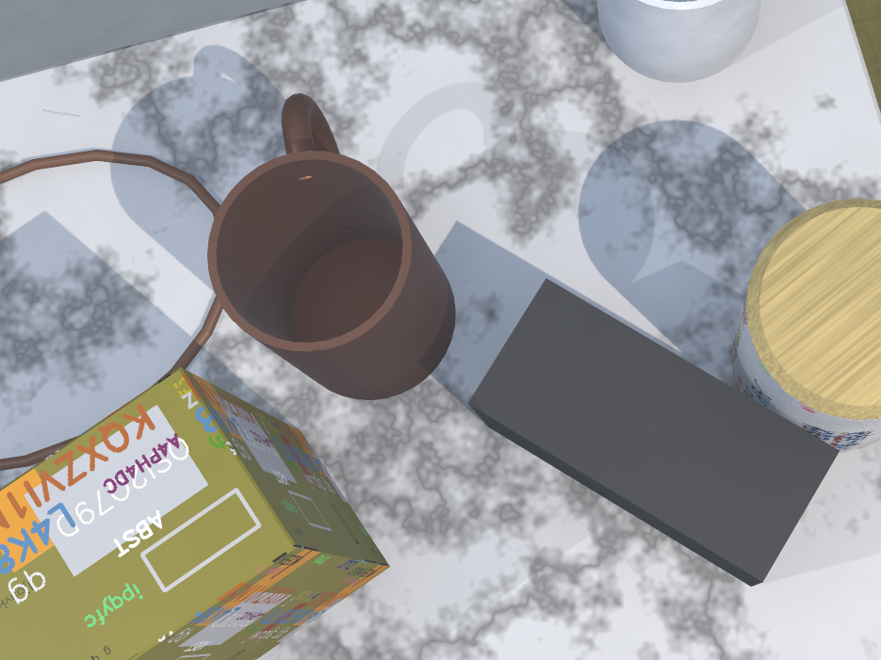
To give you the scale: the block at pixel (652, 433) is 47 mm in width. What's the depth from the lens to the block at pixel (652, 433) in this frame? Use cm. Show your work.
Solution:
Physical size: about 4.7 cm (as stated)
Edge pixels: (610, 500), (691, 363)
Apparent size = sqrt((691 - 610)^2 + (500 - 363)^2) = 159 px
Focal length: about 1560 px
Distance from the camera = focal length * physical size / apparent size = 1560 * 4.7 / 159 = 46.1 cm
